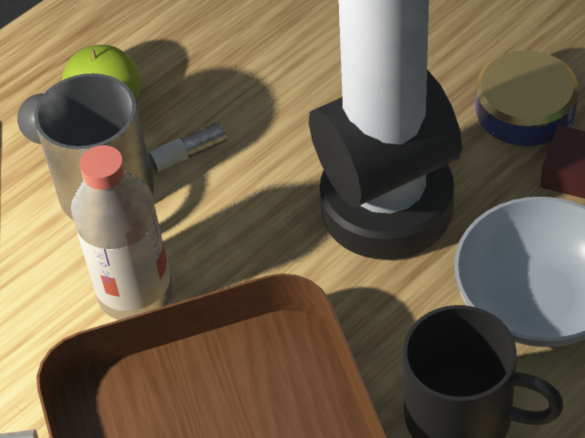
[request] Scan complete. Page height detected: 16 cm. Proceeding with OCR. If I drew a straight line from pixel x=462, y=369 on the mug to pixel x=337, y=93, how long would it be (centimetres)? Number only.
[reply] 30.1
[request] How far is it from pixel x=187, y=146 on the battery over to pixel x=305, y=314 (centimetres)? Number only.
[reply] 19.1
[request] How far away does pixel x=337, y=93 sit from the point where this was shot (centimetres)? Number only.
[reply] 133.6
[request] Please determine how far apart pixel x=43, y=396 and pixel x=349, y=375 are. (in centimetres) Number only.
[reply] 22.2
